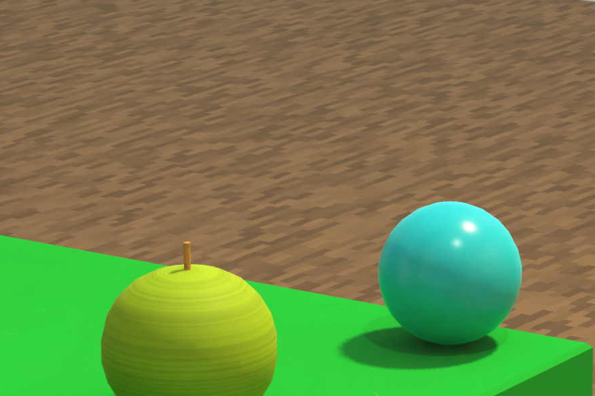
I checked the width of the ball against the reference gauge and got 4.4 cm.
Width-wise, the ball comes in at 4.4 cm.
